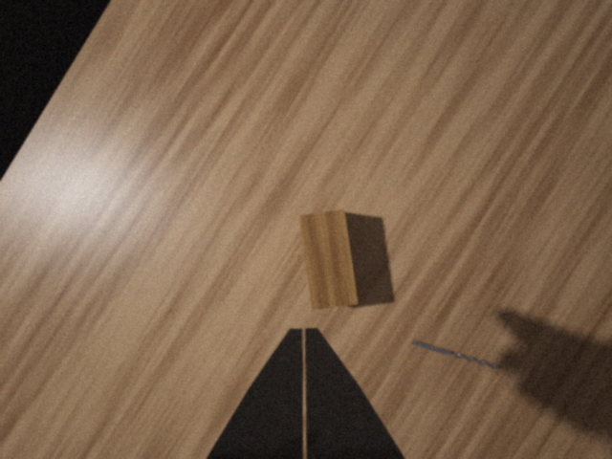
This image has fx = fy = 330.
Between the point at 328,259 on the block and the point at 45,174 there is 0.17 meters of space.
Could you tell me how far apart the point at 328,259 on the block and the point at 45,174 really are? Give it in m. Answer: 0.17 meters
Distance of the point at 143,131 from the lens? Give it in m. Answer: 0.186 meters
